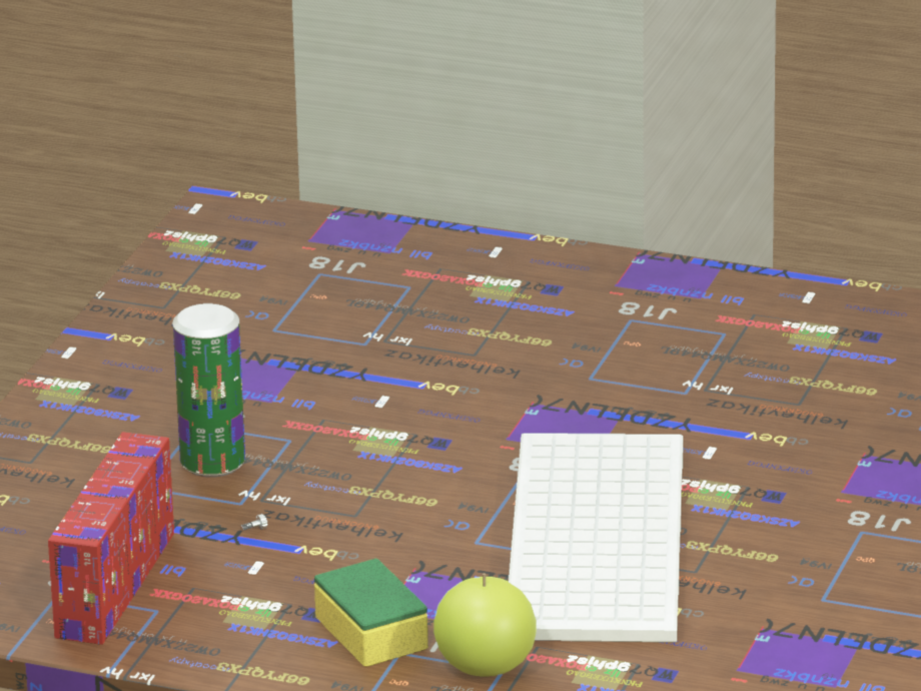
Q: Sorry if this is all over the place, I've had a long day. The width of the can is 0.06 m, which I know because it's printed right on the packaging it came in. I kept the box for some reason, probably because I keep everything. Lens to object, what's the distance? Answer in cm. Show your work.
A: Actual size ≈ 6.0 cm (from the question)
Endpoints: (176, 392), (241, 389)
Size in pixels = √((241 − 176)² + (392 − 389)²) = 65 px
Focal length ≈ 5190 px
Distance = focal length × actual size ÷ size in pixels = 5190 × 6.0 ÷ 65 = 479.1 cm
